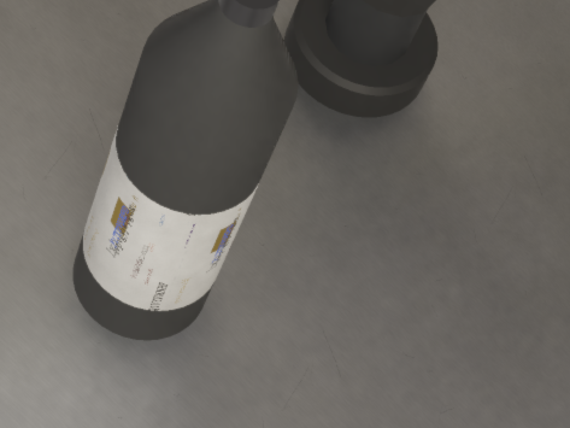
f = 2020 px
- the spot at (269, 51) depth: 107 centimetres
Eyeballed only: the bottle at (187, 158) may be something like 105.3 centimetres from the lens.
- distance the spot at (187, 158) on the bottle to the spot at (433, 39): 36.3 centimetres
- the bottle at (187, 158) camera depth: 110.3 centimetres
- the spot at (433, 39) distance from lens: 141.8 centimetres
